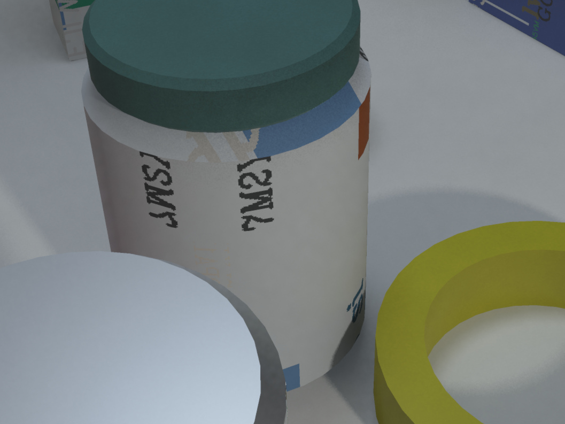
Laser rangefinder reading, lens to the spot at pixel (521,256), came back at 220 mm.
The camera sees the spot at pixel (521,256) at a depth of 220 mm.
